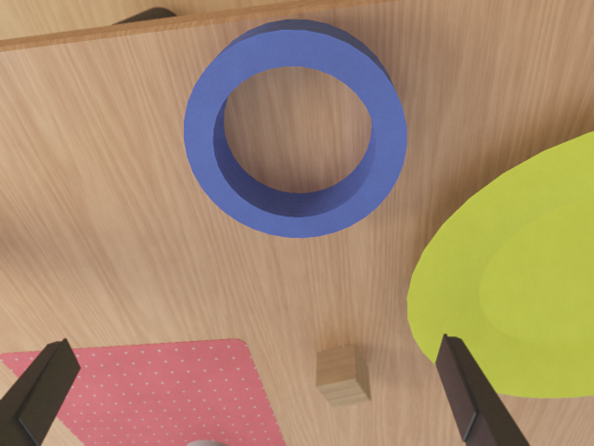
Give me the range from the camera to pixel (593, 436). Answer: 35.8 centimetres
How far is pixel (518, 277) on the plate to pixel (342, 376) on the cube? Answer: 13.4 centimetres
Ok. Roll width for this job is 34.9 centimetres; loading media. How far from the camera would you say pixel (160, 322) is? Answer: 30.3 centimetres
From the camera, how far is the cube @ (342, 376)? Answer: 28.4 centimetres
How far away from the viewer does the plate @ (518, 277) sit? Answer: 24.9 centimetres
